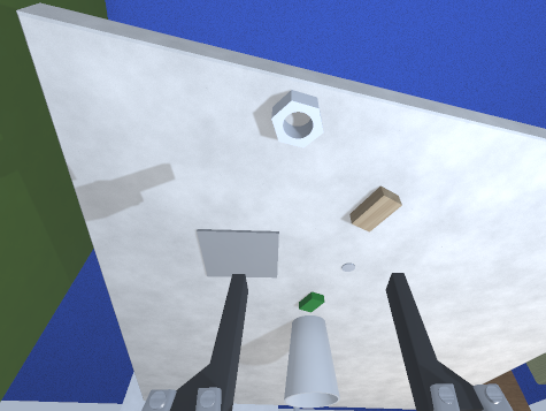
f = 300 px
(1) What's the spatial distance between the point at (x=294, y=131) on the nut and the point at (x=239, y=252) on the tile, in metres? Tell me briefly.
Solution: They're about 0.193m apart.
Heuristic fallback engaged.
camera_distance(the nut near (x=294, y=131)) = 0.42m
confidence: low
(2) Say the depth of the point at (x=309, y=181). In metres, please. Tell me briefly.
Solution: It's 0.305m away.
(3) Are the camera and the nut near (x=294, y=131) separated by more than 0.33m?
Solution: Nope
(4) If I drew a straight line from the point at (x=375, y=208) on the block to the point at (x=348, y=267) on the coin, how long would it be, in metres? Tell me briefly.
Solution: 0.13m or so.
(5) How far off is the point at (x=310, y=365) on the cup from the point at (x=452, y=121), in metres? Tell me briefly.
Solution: I get 0.385m.
